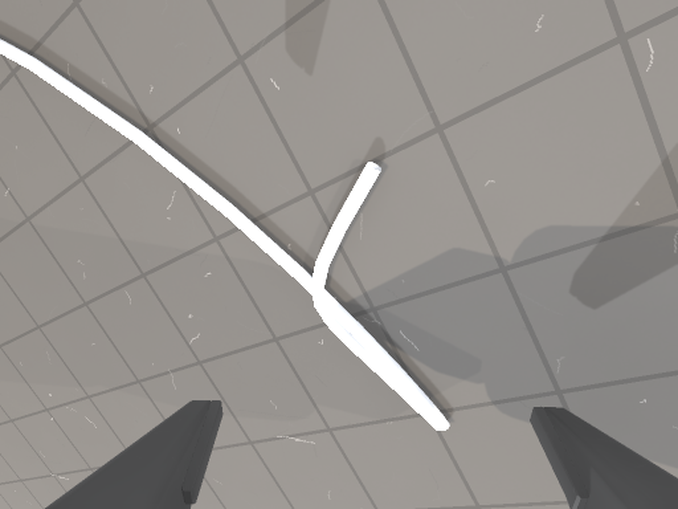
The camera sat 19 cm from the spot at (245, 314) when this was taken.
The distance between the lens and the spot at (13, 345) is 26.7 cm.
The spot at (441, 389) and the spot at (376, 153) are 9 cm apart.
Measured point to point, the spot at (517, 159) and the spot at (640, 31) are 3.9 cm apart.
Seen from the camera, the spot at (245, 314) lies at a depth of 19 cm.
